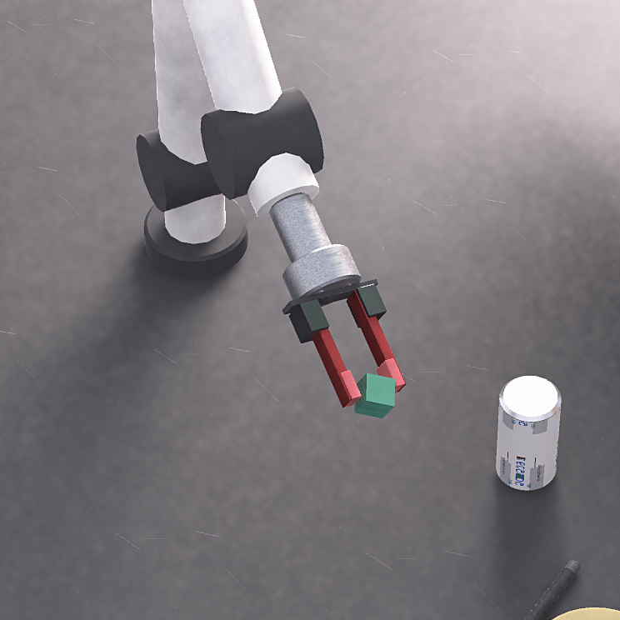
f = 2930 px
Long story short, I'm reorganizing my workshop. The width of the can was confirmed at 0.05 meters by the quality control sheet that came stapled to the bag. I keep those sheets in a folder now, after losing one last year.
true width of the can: 0.05 meters
